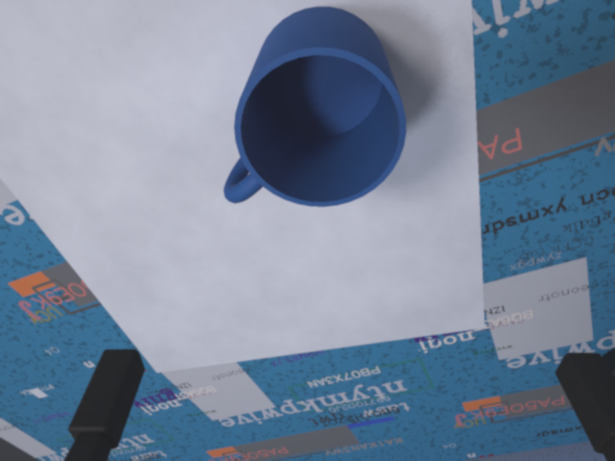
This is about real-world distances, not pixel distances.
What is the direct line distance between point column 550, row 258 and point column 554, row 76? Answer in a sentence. The Euclidean distance from point column 550, row 258 to point column 554, row 76 measures 5.8 inches.
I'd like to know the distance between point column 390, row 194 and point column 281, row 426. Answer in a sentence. The segment joining point column 390, row 194 and point column 281, row 426 has a length of 13.3 inches.
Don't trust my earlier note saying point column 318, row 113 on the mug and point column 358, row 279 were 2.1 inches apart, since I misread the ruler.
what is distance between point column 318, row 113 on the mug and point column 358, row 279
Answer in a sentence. Measured in 3D, the distance from point column 318, row 113 on the mug to point column 358, row 279 is 5.9 inches.
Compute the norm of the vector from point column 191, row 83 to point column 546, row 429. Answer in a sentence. The direct distance between point column 191, row 83 and point column 546, row 429 works out to 20.4 inches.
